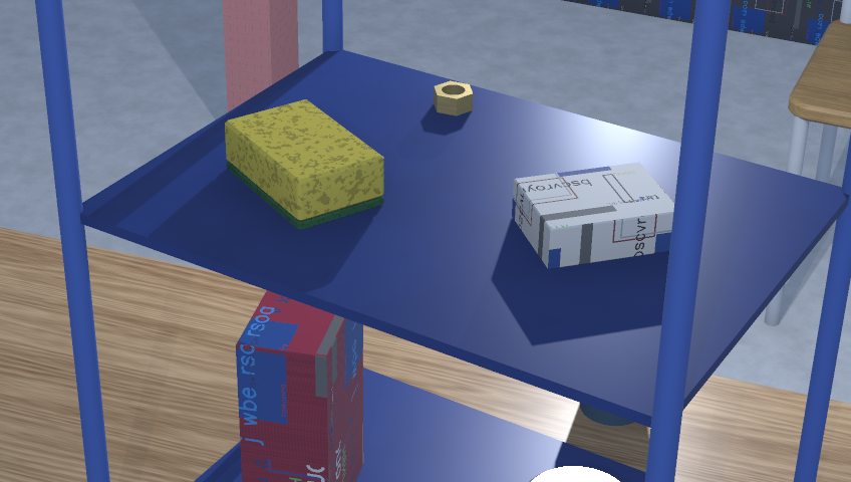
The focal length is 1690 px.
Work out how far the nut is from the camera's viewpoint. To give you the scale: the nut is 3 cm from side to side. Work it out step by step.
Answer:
Actual size = 3.0 cm, as given
Opposite edges: (434, 98), (472, 98)
Apparent size = 472 − 434 = 38 px
Depth = focal length × actual size / apparent size = 1690 × 3.0 / 38 = 133.4 cm
